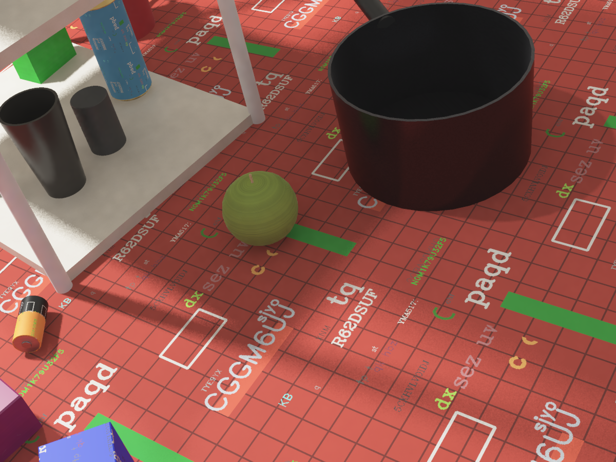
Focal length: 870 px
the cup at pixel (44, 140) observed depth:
89 cm
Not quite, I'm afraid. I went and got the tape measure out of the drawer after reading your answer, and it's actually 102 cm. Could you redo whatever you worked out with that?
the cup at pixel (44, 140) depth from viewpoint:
102 cm
